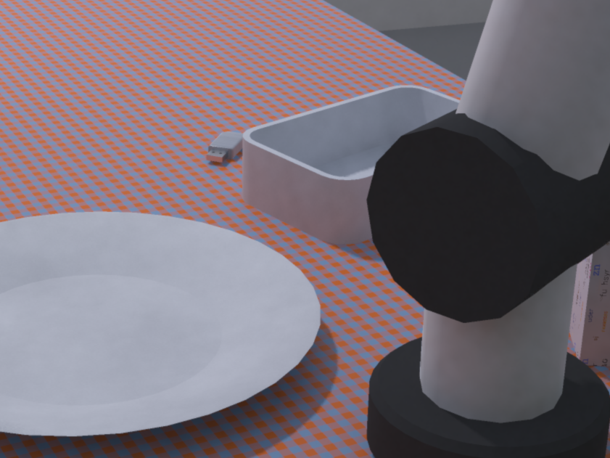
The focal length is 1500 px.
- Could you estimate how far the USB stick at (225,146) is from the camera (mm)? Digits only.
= 1059
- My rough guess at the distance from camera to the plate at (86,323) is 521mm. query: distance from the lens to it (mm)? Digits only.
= 831
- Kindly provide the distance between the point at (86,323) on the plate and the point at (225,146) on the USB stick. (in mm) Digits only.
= 262
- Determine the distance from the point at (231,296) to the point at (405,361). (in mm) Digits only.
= 149
